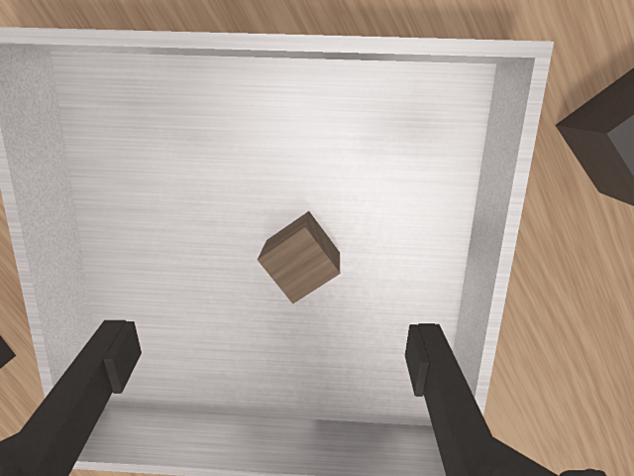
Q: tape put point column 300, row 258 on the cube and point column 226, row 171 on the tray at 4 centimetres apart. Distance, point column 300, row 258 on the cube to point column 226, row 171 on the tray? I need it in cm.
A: 4 centimetres
